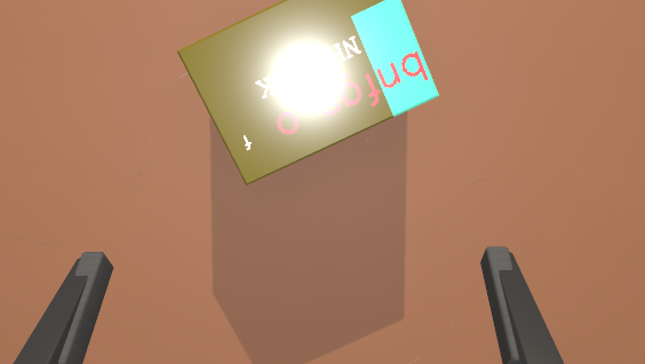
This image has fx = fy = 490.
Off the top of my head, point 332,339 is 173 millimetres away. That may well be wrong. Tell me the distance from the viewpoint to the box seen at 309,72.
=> Estimated at 179 millimetres.
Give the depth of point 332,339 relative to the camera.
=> Looks like 266 millimetres.
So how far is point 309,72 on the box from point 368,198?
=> roughly 91 millimetres
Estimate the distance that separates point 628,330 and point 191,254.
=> roughly 244 millimetres
